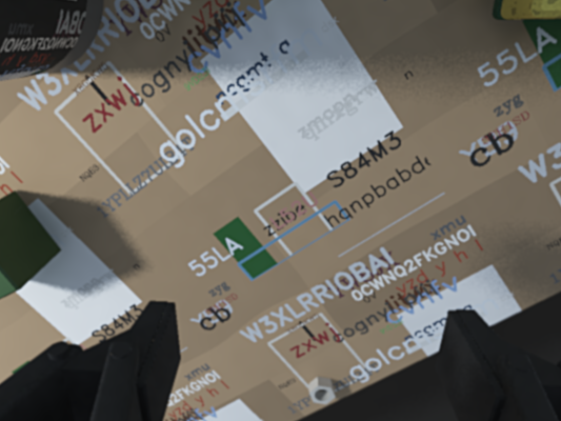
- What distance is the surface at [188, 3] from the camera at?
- approximately 161 millimeters
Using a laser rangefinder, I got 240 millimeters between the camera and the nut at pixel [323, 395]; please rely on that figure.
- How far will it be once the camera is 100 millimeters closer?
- 140 millimeters
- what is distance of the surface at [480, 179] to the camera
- approximately 189 millimeters
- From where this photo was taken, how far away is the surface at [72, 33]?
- approximately 146 millimeters
